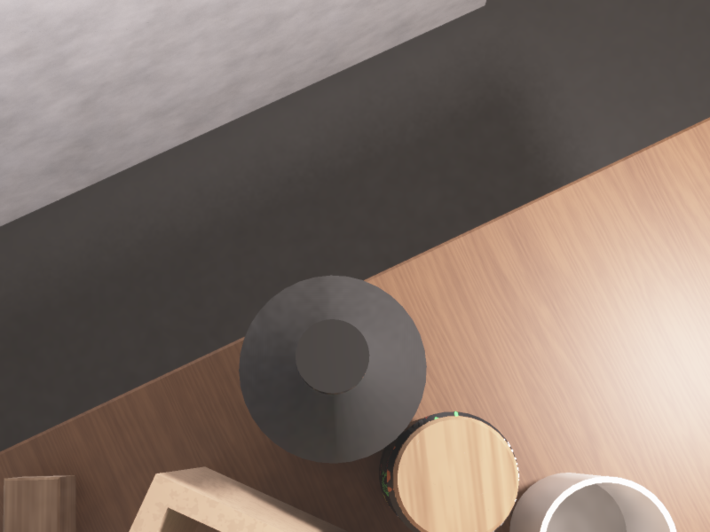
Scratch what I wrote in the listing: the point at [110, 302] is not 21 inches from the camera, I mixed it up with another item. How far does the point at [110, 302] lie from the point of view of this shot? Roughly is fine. Around 56 inches
